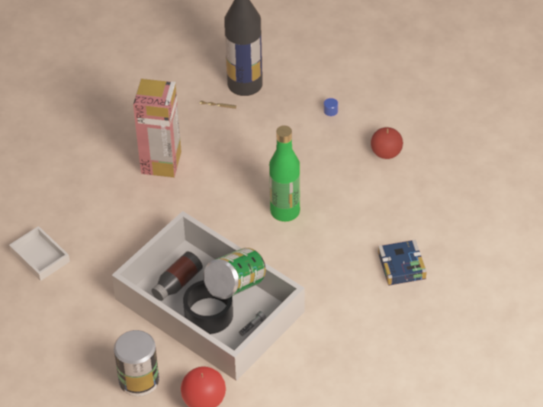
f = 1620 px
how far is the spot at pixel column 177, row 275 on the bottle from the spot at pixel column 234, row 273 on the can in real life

Approx. 0.16 meters.

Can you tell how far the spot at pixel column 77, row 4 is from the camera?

Approx. 3.62 meters.

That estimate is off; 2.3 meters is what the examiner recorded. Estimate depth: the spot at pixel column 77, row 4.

2.3 meters.

